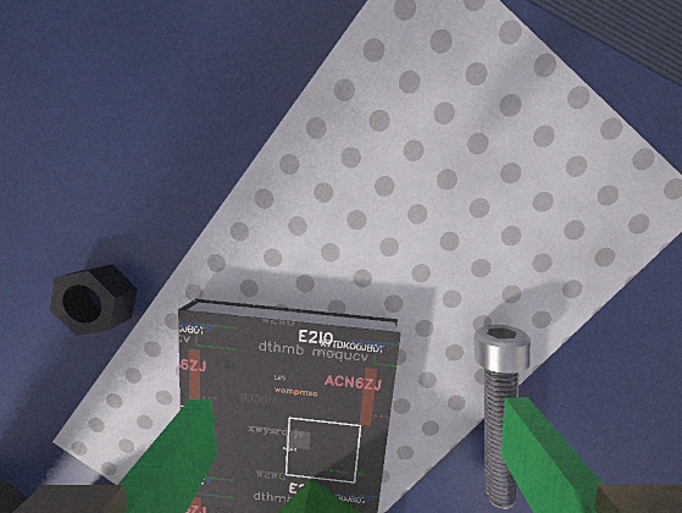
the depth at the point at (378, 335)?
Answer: 19.3 cm
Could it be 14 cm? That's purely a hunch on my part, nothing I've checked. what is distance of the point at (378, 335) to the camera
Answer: 19.3 cm
